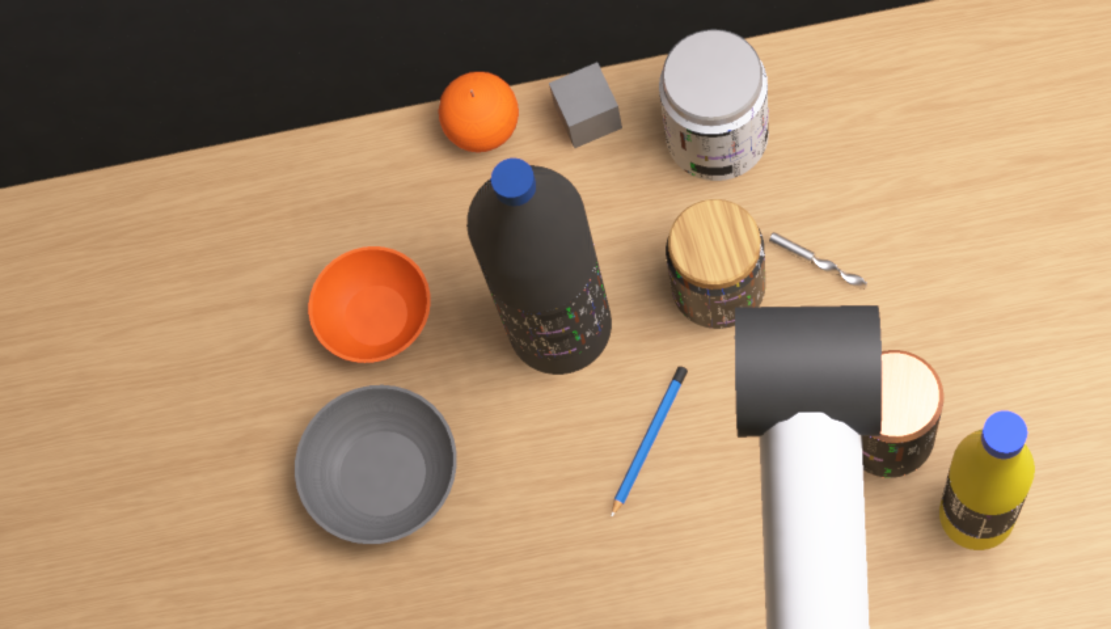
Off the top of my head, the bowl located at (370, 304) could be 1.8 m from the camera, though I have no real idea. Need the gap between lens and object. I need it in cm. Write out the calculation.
Real size ≈ 10.0 cm
Endpoints: (309, 304), (429, 304)
Size in the image = 429 - 309 = 120 px
Focal length ≈ 2050 px
Distance from the camera = focal length * real size / size in the image = 2050 * 10.0 / 120 = 170.8 cm
